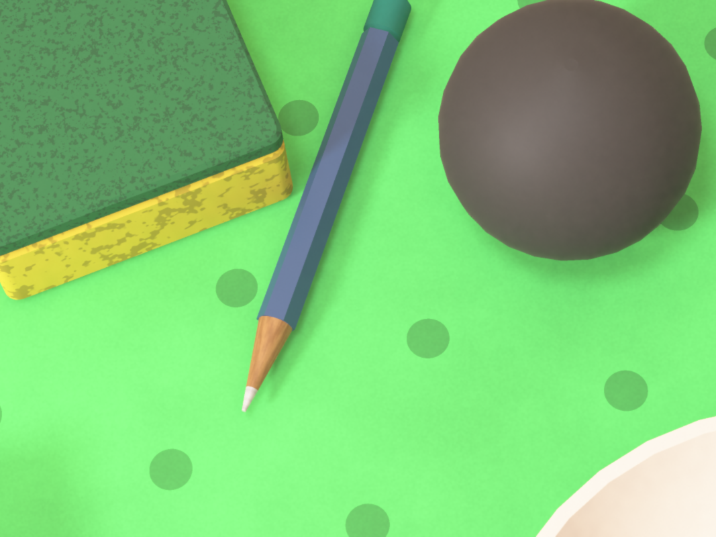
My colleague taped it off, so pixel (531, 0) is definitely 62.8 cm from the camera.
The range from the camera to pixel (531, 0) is 62.8 cm.
